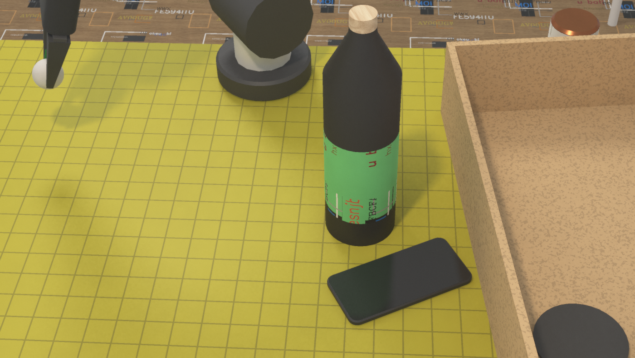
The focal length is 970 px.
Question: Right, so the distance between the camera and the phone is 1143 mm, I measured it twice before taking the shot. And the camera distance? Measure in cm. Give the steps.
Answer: Distance = 114.3 cm (your figure)
Answer: 114.3 cm
